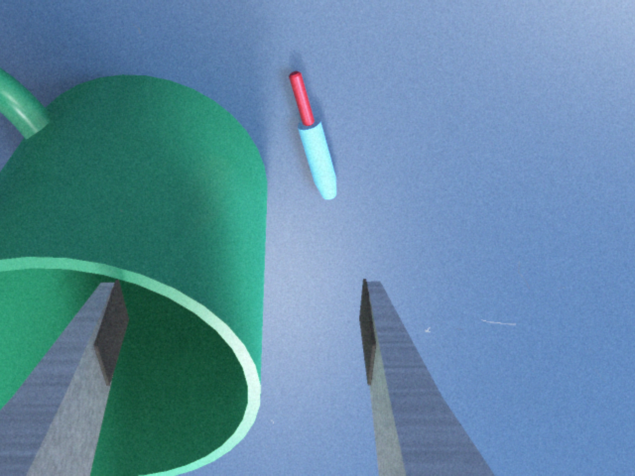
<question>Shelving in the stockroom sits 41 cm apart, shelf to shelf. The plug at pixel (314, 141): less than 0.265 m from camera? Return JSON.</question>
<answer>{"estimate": true}</answer>
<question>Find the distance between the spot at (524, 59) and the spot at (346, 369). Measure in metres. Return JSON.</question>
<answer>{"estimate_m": 0.157}</answer>
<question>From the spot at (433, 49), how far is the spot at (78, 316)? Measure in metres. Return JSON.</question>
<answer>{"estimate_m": 0.133}</answer>
